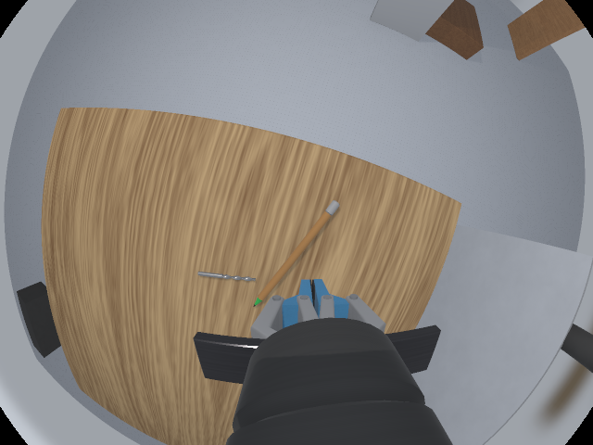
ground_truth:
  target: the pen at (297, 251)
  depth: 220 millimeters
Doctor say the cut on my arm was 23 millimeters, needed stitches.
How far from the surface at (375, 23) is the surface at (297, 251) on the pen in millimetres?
1742 millimeters.
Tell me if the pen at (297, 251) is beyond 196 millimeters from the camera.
Yes.
